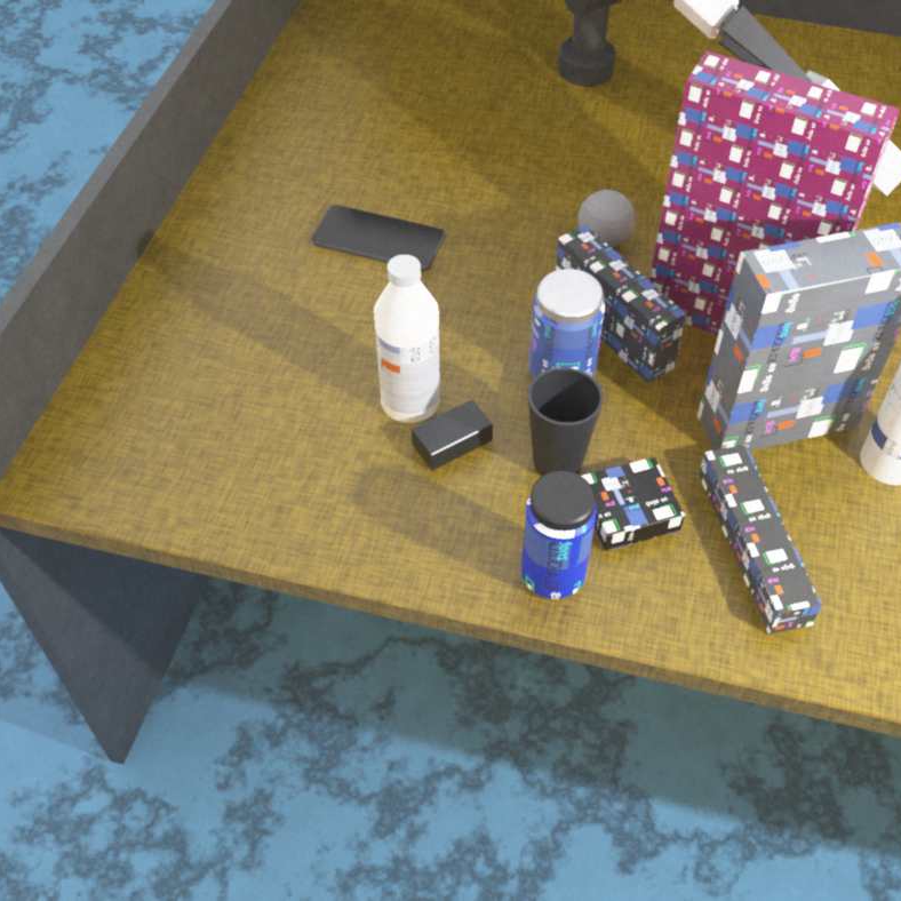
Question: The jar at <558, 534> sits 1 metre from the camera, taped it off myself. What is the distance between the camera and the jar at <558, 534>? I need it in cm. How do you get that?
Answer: Depth ≈ 100.0 cm (as stated)
There's nothing to calculate: the depth is 100.0 cm.
